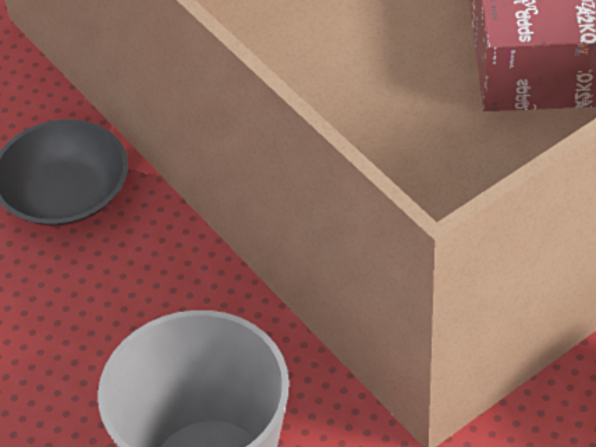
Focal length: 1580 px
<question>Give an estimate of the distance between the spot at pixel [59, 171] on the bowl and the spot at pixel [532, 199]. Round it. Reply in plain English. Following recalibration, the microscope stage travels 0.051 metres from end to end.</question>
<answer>Roughly 0.32 metres.</answer>
